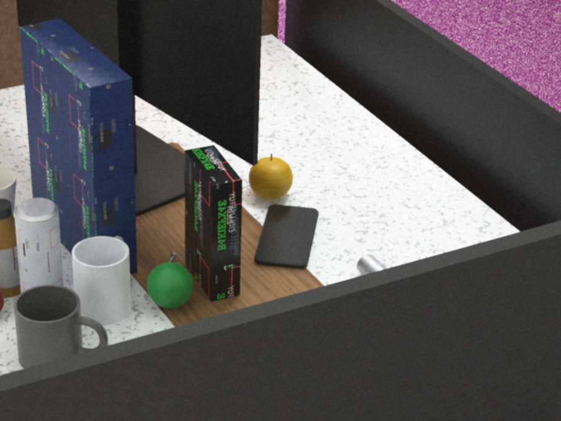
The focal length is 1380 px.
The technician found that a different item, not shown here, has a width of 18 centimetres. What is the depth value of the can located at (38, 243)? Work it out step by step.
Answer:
Physical size ≈ 5.2 cm
Endpoints: (17, 246), (60, 242)
Size in pixels = √((60 - 17)² + (246 - 242)²) = 43 px
Distance = focal length · physical size / size in pixels = 1380 · 5.2 / 43 = 166.9 cm
